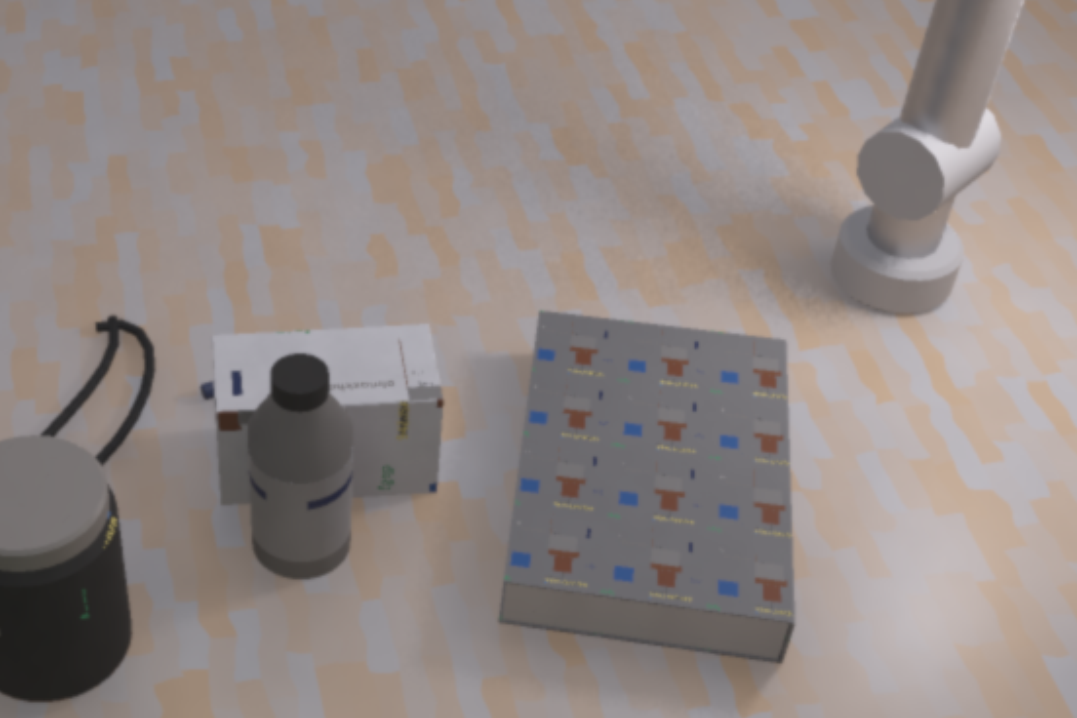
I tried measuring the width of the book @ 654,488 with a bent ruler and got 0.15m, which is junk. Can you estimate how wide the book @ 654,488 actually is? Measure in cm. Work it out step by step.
Distance from the camera ≈ 91.5 cm
Edges: (520, 467), (791, 502)
Span in the image = sqrt((791 - 520)^2 + (502 - 467)^2) = 273 px
Focal length ≈ 1660 px
True span = distance from the camera * span in the image / focal length = 91.5 * 273 / 1660 = 15.0 cm
